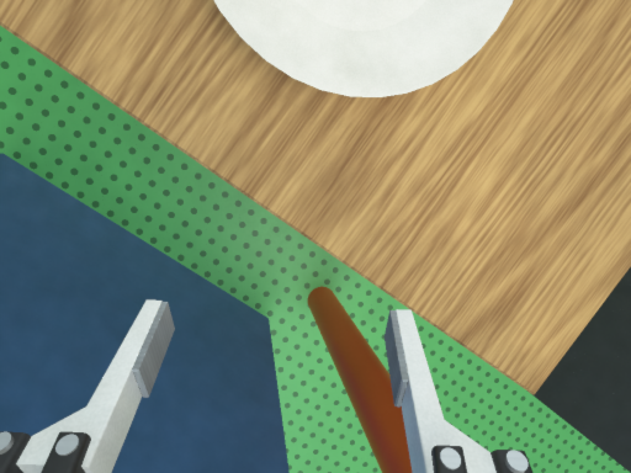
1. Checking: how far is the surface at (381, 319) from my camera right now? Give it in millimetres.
Approx. 1334 mm
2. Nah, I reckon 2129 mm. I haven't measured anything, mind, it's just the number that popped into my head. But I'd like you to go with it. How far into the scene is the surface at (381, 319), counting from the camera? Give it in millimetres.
Approx. 1334 mm
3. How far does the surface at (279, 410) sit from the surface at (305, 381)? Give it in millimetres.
Approx. 567 mm
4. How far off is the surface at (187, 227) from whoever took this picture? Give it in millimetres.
Approx. 1186 mm
